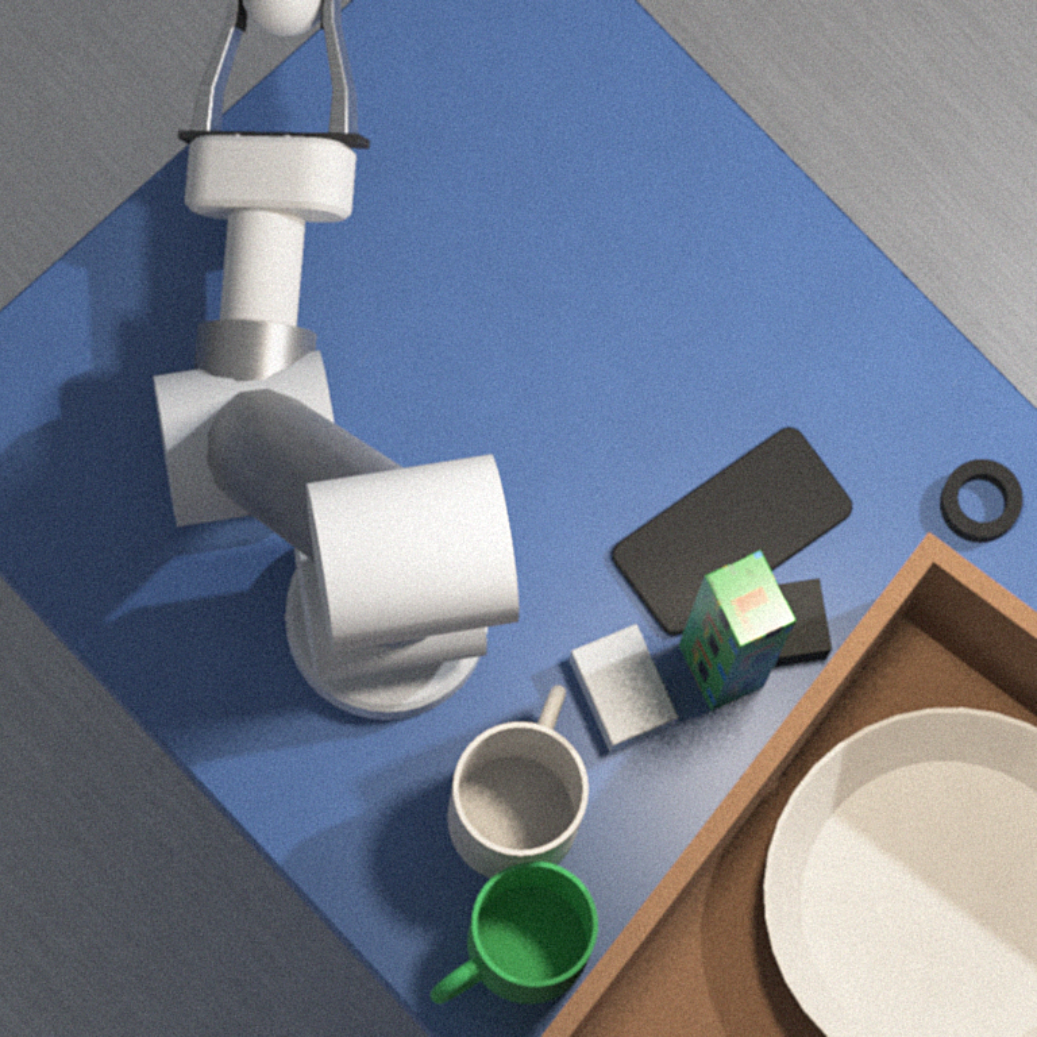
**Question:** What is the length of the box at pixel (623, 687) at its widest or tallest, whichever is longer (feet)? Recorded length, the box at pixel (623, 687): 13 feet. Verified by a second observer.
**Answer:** That 13 feet doesn't fit this picture. I'd estimate 0.2 feet.

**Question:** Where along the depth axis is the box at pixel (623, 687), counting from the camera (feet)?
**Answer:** 11 feet

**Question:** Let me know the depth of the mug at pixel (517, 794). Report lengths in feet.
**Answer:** 11 feet

